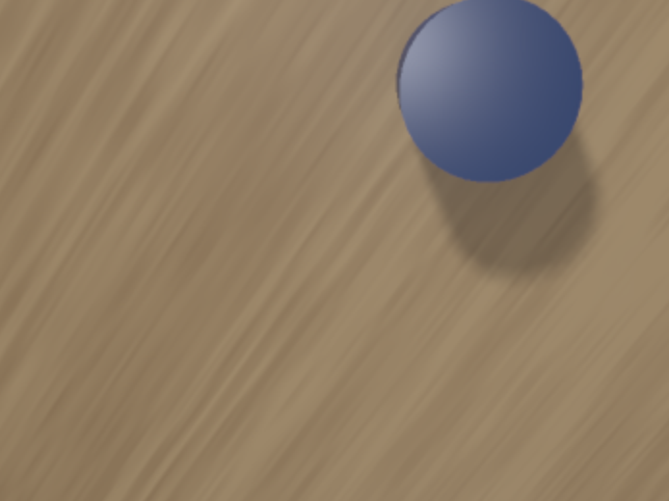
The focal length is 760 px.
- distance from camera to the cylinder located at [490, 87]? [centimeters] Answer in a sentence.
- Measured from the camera, the cylinder located at [490, 87] is 15.7 centimeters away.
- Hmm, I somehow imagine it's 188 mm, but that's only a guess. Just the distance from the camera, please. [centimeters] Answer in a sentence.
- The cylinder located at [490, 87] is at a depth of 15.7 centimeters.
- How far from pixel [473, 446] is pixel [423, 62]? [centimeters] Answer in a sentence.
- The Euclidean distance from pixel [423, 62] to pixel [473, 446] measures 11.2 centimeters.
